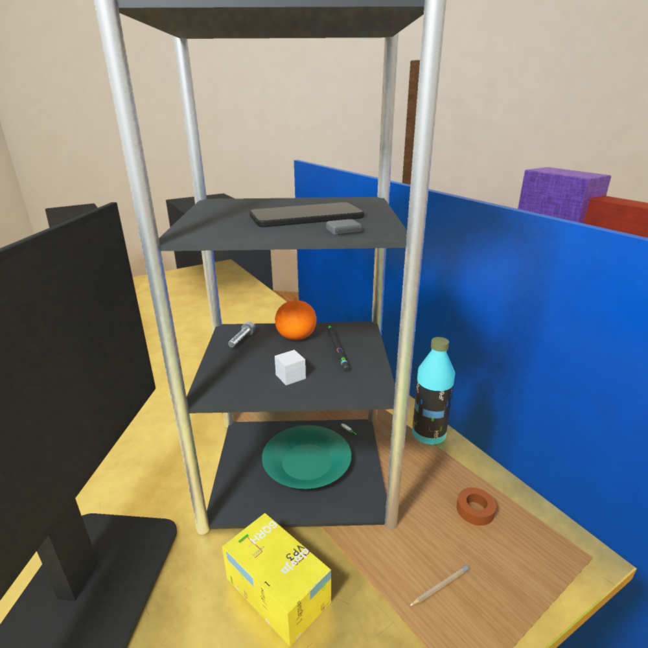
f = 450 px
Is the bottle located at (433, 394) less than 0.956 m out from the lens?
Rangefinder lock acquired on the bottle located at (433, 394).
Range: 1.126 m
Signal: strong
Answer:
No
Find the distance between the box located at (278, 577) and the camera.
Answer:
About 0.774 m
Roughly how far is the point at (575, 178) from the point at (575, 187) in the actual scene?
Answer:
About 0.048 m
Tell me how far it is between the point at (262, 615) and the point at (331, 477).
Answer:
About 0.322 m
